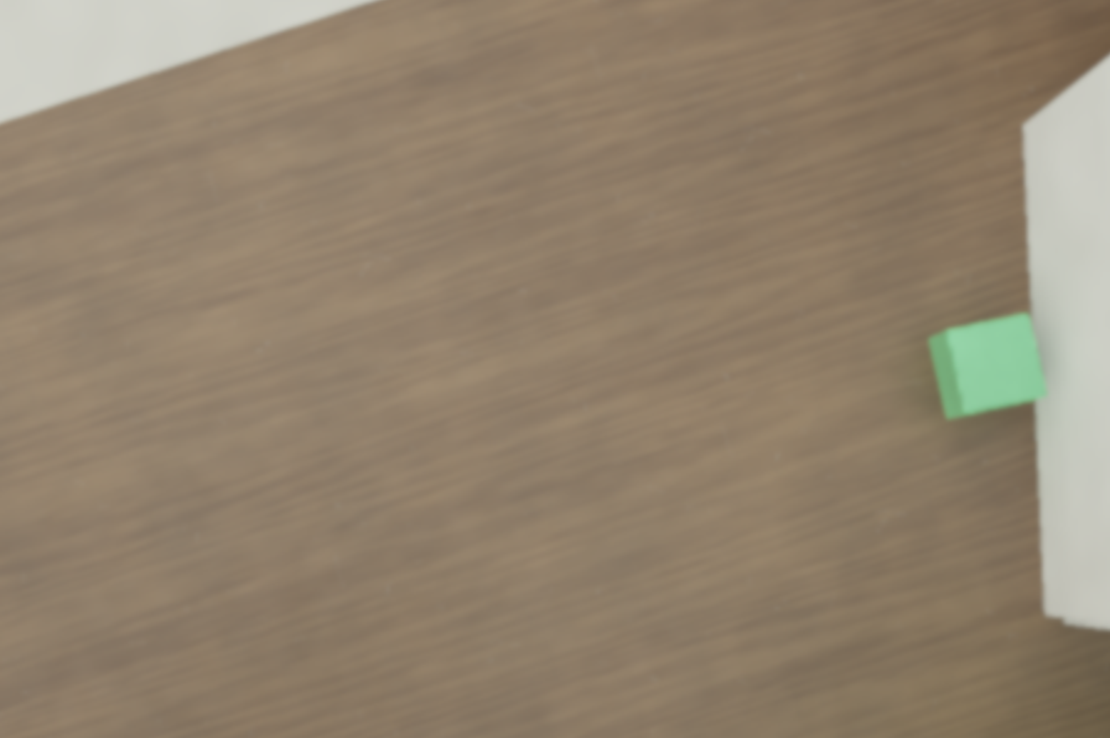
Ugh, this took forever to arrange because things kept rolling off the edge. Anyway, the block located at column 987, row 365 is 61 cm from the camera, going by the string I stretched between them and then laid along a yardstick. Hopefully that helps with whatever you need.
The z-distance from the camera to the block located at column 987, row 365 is 61 cm.
